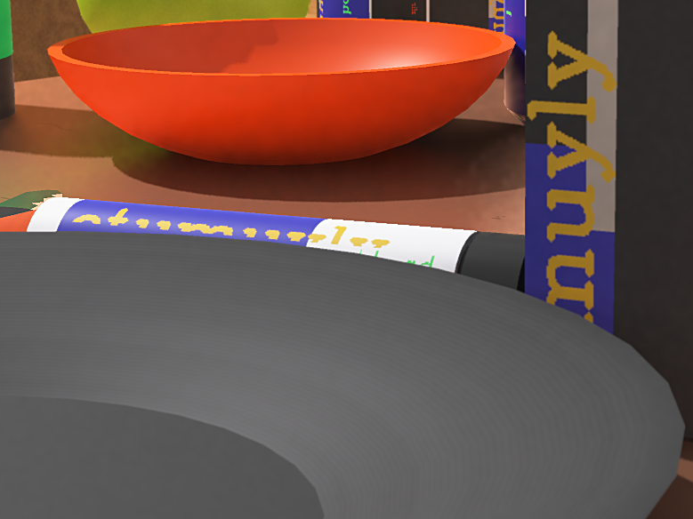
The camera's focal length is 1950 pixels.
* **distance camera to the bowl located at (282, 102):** 39.3 cm.
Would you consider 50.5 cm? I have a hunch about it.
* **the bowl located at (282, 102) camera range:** 39.3 cm.
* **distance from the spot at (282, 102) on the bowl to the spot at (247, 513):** 19.6 cm.
